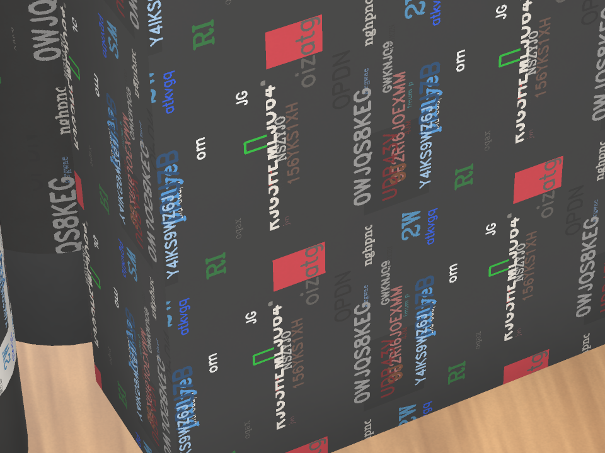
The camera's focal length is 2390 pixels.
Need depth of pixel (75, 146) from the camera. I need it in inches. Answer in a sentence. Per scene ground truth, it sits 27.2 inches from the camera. The camera depth at pixel (75, 146) is 27.2 inches.
